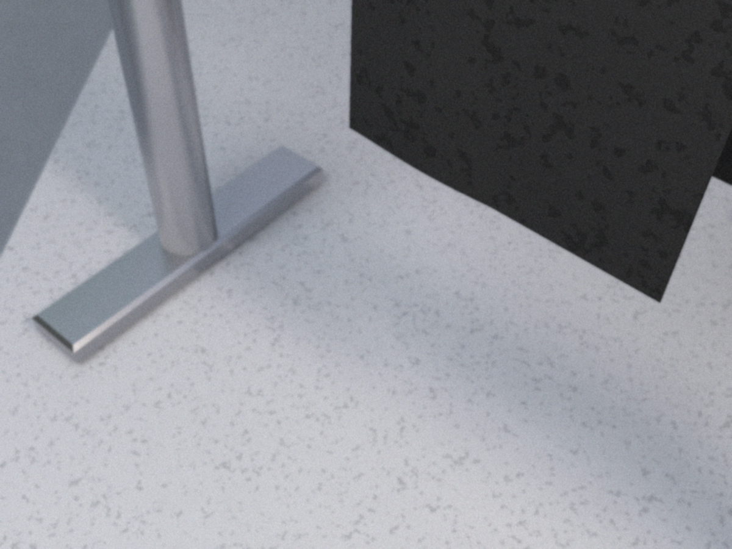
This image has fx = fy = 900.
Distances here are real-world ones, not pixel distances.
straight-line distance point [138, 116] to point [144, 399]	12 centimetres
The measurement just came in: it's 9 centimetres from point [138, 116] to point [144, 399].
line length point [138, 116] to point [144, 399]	9 centimetres
